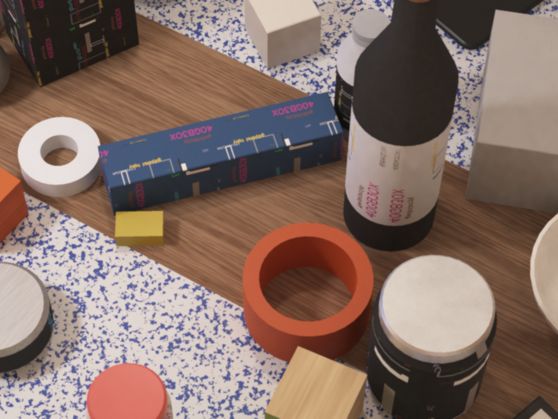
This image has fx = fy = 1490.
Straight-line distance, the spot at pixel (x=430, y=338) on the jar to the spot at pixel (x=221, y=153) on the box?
Approx. 269 mm
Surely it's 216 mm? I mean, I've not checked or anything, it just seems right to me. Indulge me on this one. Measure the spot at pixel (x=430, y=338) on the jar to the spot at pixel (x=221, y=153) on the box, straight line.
Approx. 269 mm
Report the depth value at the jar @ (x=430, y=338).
Approx. 1045 mm
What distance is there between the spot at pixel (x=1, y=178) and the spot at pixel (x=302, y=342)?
Approx. 280 mm
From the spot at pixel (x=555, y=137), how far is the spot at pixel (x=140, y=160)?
Approx. 334 mm
